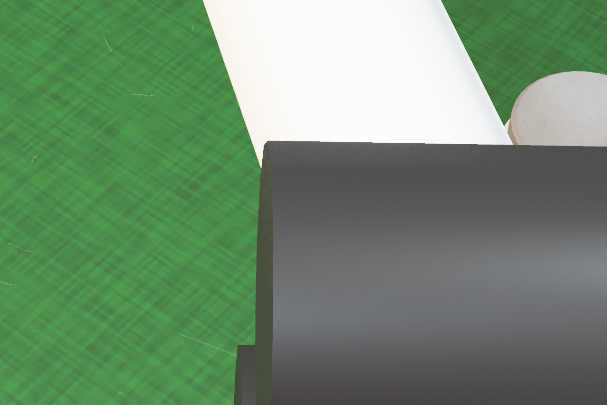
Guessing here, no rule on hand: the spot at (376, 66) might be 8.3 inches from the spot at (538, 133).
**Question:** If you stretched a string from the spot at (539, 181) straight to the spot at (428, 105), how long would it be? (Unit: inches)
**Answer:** 1.8 inches

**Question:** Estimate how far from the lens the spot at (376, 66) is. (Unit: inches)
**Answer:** 18.5 inches

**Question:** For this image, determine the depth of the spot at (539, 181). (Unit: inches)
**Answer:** 16.7 inches

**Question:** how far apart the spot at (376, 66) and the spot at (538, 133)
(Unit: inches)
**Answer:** 10.7 inches

